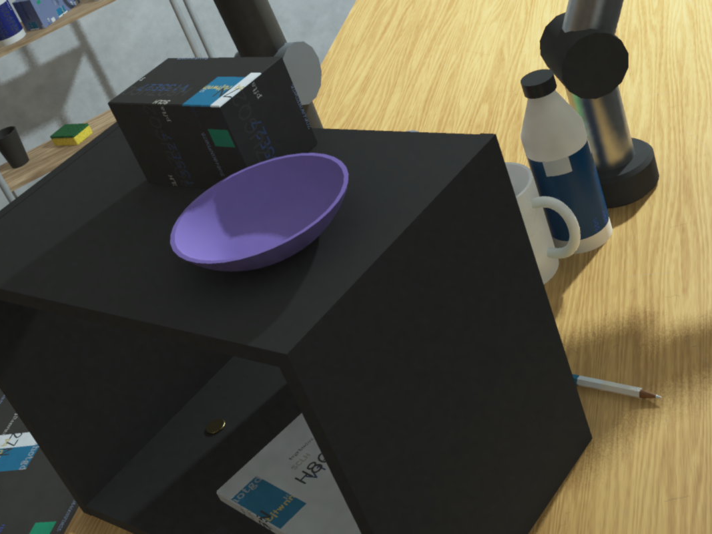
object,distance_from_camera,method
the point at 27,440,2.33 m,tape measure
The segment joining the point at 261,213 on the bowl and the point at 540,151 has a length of 0.36 m.
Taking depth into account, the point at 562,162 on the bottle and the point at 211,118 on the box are 0.39 m apart.
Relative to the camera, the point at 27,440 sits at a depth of 2.33 m.
